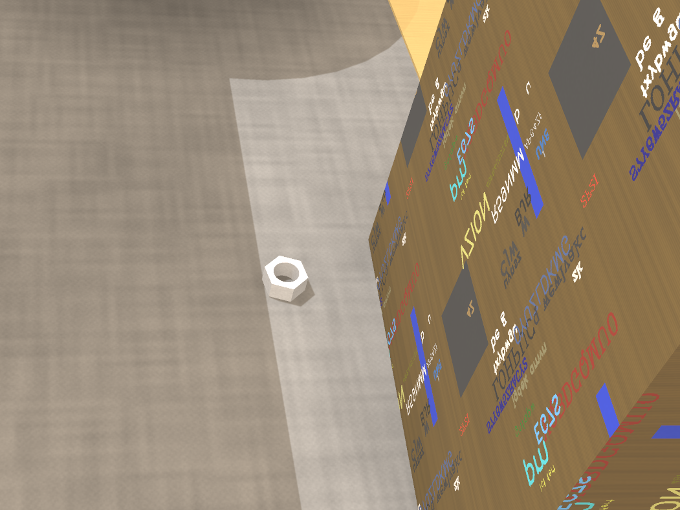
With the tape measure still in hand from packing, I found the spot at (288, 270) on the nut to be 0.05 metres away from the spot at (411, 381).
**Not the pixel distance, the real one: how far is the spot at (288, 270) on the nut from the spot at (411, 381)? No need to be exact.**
0.05 metres

